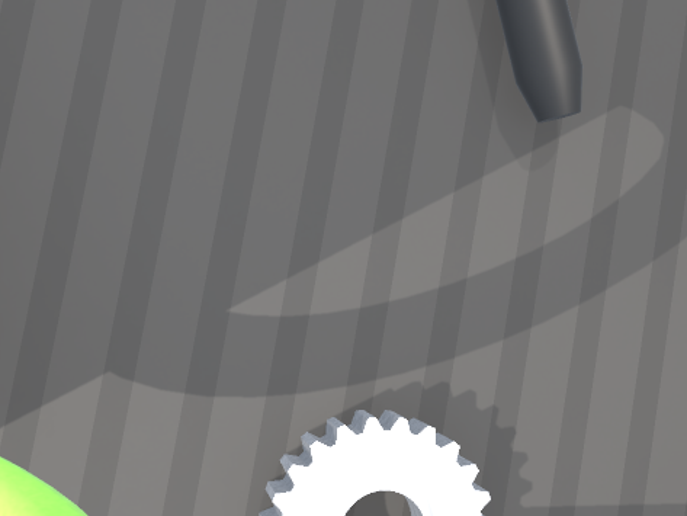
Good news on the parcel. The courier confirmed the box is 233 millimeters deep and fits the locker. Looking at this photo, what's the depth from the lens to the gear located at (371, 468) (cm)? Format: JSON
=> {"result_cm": 13.3}
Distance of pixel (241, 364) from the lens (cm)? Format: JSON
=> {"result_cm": 13.8}
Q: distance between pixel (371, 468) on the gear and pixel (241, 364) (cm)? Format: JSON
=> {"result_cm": 2.5}
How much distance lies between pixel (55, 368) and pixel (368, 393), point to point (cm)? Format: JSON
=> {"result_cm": 4.7}
